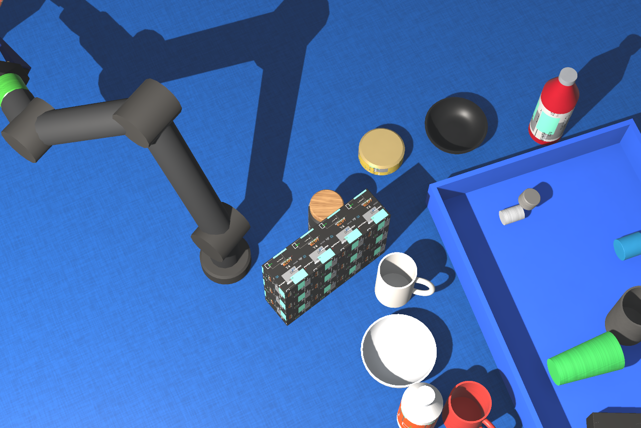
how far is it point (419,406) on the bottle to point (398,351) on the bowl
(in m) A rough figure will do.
0.2 m or so.
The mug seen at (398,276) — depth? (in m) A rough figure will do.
Depth: 1.9 m.
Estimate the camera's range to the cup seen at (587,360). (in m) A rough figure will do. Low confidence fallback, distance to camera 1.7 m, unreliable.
Close to 1.8 m.
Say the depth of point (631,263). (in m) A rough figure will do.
That's 1.9 m.
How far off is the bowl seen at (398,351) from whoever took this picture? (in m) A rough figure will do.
It's about 1.9 m away.
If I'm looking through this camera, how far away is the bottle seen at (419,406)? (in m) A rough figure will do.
Looks like 1.7 m.
